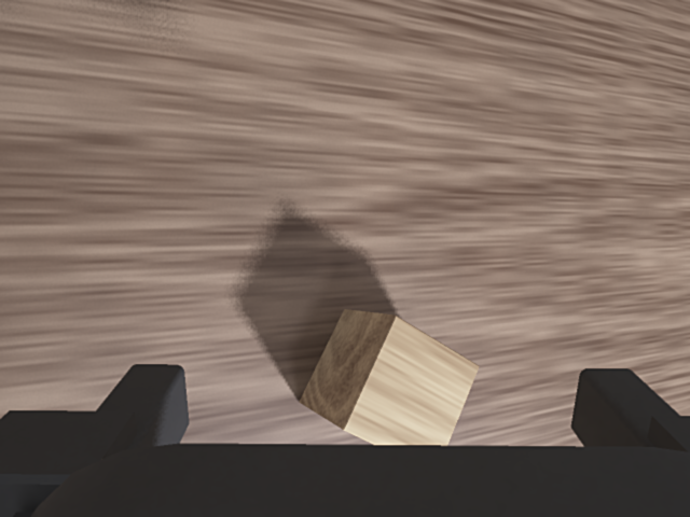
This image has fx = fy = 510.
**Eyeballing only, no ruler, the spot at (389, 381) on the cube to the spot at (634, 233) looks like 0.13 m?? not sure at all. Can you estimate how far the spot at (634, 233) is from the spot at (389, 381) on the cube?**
0.239 m

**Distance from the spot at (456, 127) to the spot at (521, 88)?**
0.057 m

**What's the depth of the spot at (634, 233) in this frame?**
0.345 m

